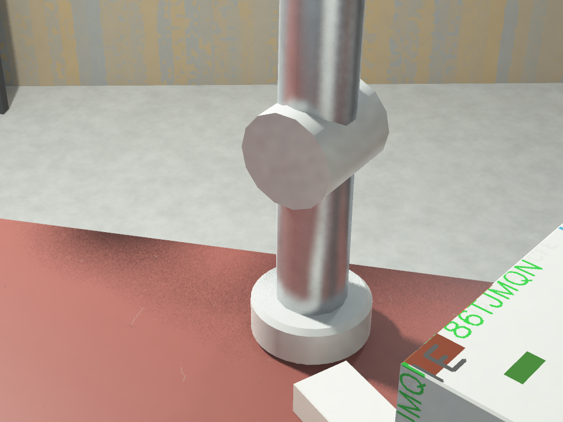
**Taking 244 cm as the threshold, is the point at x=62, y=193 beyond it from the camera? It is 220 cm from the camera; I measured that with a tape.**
No.

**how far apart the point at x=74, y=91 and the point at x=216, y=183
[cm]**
60.5 cm.

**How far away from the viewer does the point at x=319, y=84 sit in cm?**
51.7 cm.

